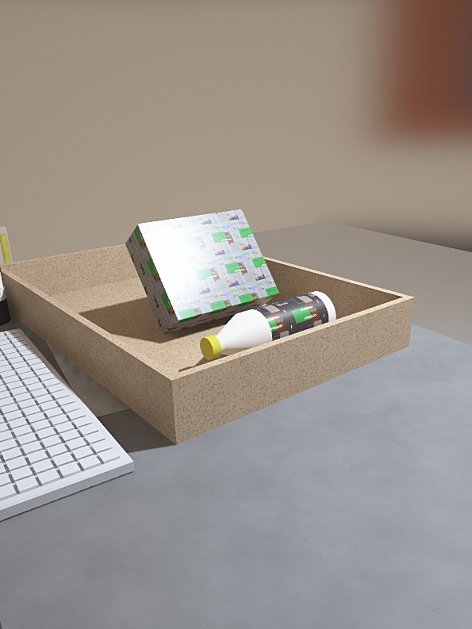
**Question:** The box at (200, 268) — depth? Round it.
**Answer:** About 85 centimetres from the camera.

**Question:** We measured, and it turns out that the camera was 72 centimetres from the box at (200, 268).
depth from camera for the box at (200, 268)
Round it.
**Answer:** It's 72 centimetres away.

